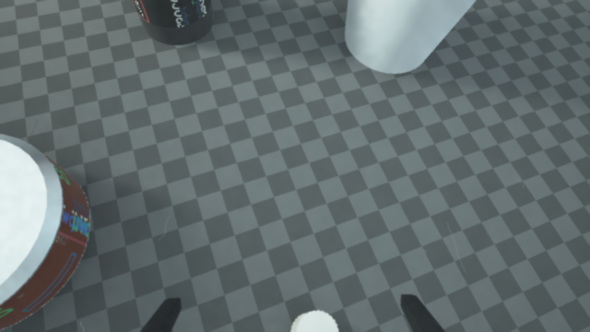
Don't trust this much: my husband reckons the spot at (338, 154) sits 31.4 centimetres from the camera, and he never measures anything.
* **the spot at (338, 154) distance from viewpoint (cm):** 20.5
